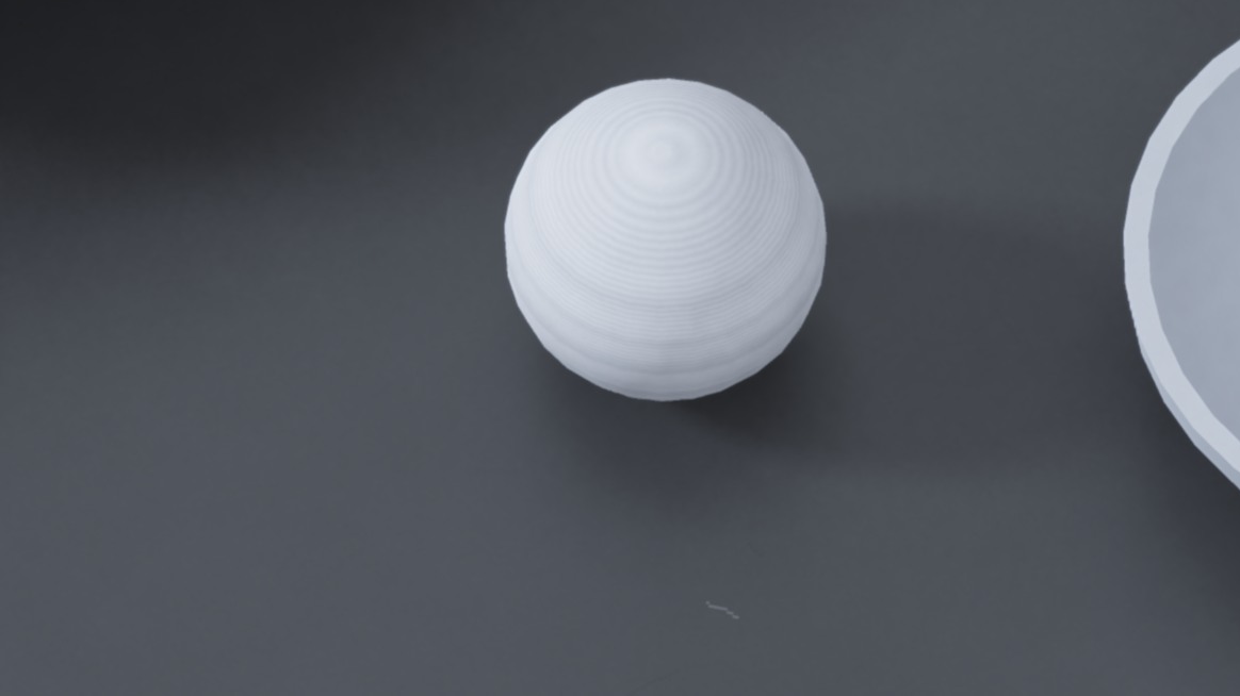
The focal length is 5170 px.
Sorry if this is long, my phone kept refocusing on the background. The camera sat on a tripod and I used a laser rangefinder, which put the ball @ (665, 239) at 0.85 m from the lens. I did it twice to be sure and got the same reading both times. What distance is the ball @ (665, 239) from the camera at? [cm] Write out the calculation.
Distance ≈ 85.0 cm (from the question)
So the depth is 85.0 cm.
